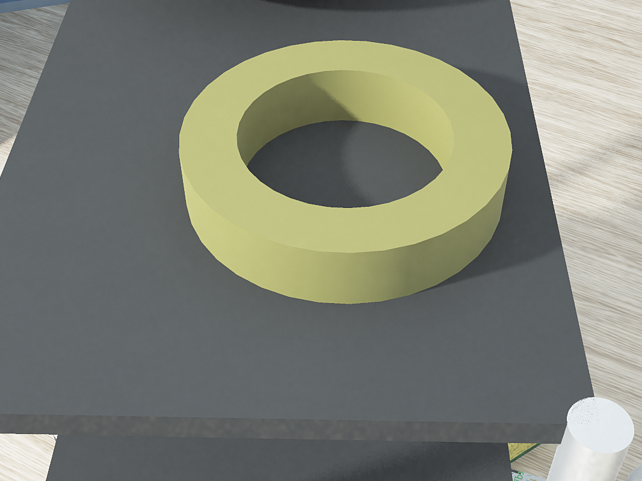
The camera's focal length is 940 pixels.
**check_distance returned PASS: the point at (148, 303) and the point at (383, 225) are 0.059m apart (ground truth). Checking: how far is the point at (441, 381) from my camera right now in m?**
0.209

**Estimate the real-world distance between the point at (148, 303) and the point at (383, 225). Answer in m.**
0.059

